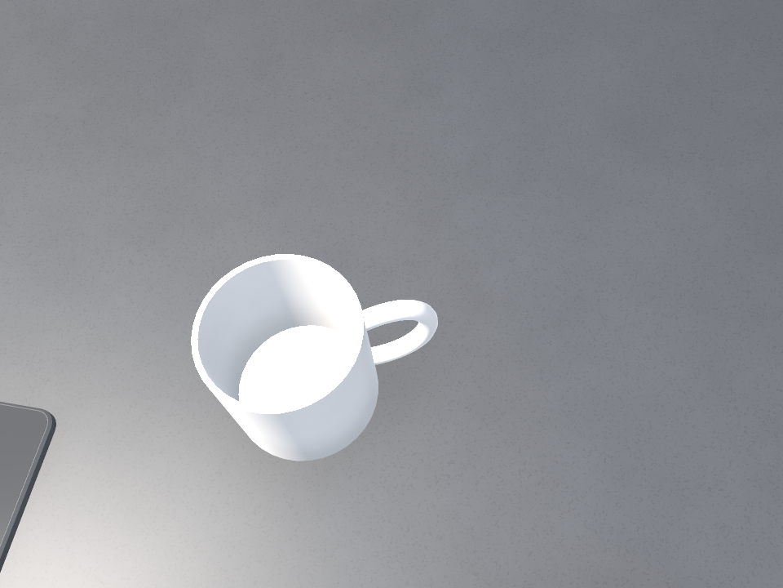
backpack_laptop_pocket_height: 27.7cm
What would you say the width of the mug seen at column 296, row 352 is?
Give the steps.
Depth ≈ 38.8 cm
Endpoints: (217, 282), (376, 399)
Span in the image = √((376 − 217)² + (399 − 282)²) = 197 px
Focal length ≈ 770 px
Physical span = depth × span in the image ÷ focal length = 38.8 × 197 ÷ 770 = 9.9 cm
